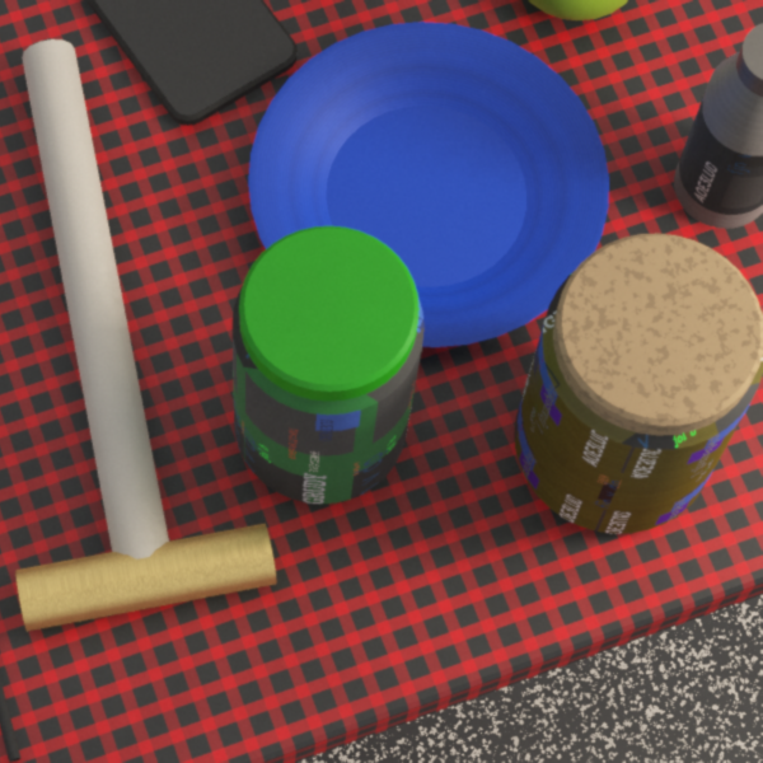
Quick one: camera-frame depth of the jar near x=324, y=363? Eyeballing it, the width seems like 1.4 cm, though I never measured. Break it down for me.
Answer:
Actual span ≈ 7.4 cm
Edges: (233, 364), (417, 364)
Span in the image = 417 - 233 = 184 px
Focal length ≈ 2370 px
Depth = focal length × actual span / span in the image = 2370 × 7.4 / 184 = 95.3 cm
